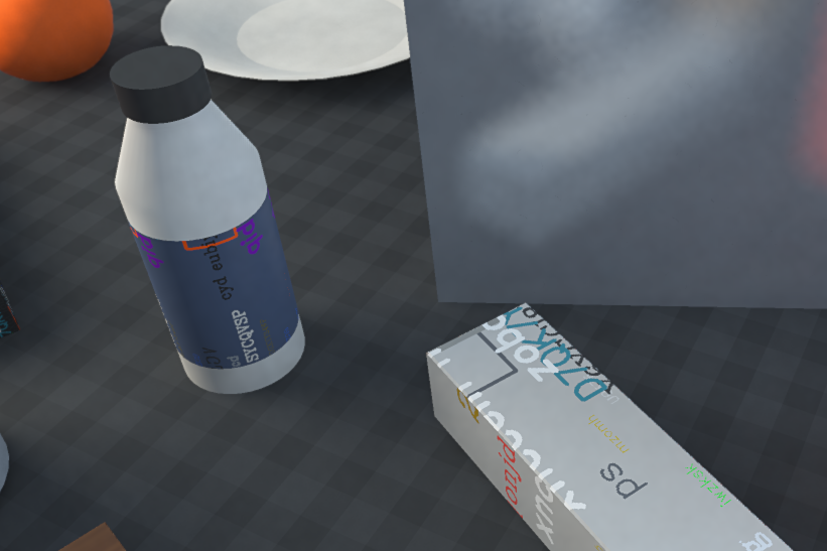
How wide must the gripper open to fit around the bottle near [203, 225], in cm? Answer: 4.9
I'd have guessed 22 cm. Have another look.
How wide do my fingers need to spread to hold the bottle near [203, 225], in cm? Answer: 4.9
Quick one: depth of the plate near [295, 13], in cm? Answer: 64.3
